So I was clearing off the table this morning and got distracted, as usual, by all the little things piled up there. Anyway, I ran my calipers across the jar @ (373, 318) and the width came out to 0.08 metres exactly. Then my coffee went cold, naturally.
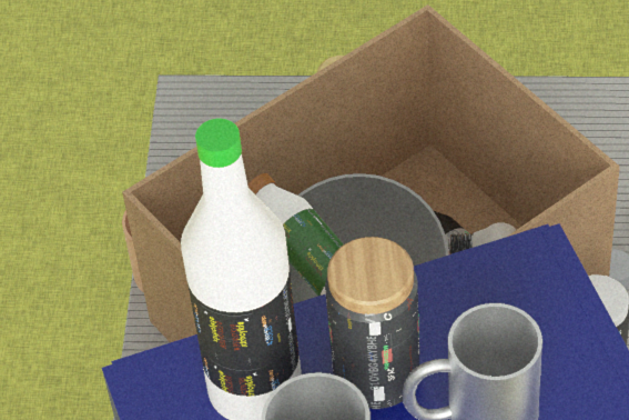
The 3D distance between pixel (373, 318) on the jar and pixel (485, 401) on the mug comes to 0.12 metres.
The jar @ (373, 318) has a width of 0.08 metres.
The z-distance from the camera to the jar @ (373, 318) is 1.75 metres.
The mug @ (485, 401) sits 1.76 metres from the camera.
